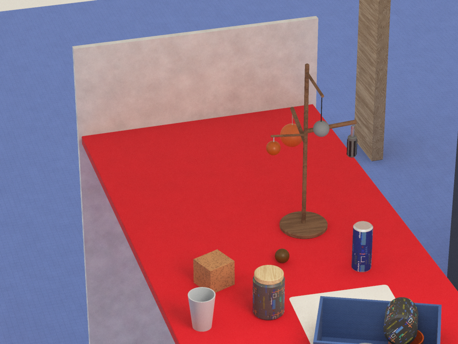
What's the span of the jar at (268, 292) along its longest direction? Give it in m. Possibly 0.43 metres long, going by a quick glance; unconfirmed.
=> I make the jar at (268, 292) about 0.14 metres.
